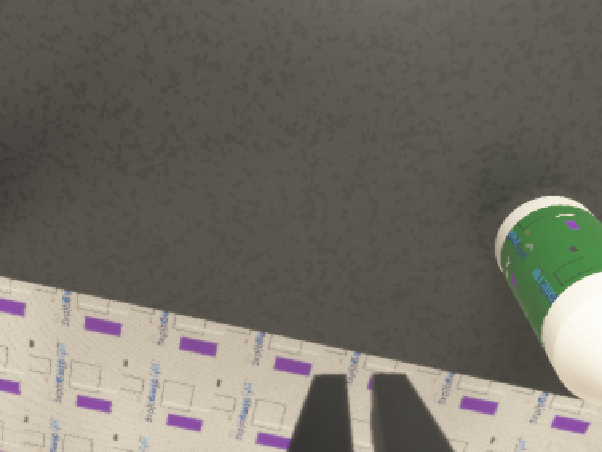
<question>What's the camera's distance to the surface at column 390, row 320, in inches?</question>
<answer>16.9</answer>
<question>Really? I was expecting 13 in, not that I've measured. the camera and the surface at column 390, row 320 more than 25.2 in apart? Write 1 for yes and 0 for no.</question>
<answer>0</answer>
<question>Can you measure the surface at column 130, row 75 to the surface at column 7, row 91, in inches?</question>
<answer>3.1</answer>
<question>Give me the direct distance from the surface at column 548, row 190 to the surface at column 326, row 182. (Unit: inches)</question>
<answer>5.4</answer>
